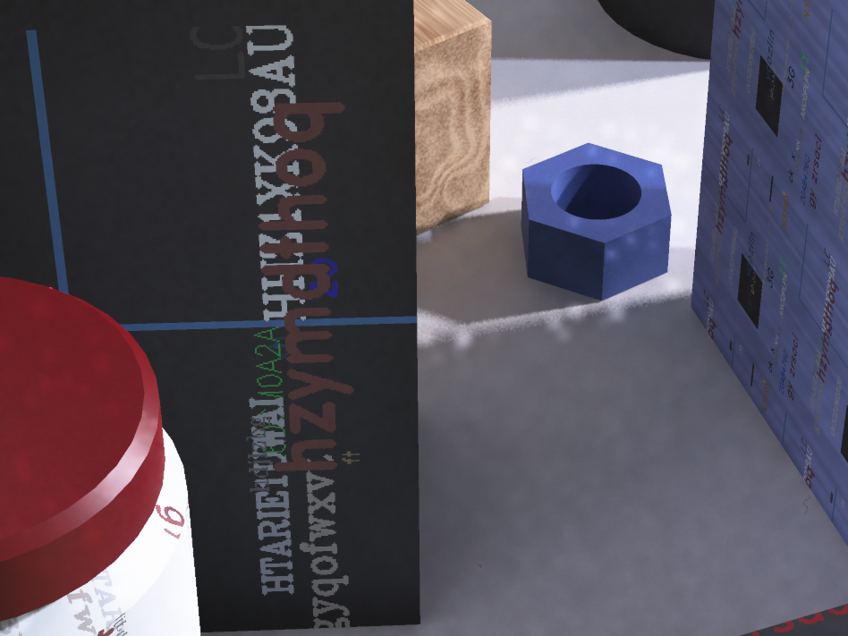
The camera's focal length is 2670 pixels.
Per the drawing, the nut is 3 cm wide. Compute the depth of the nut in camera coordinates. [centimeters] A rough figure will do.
54 cm.
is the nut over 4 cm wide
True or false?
False.
